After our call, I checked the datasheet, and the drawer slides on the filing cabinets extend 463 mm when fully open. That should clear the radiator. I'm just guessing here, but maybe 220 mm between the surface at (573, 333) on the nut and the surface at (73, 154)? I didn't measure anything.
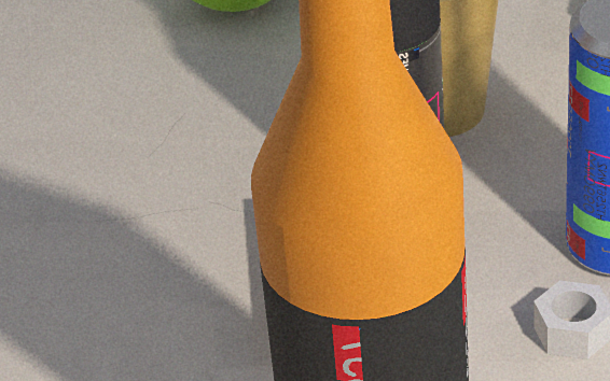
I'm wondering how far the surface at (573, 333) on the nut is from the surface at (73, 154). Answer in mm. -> 297 mm.
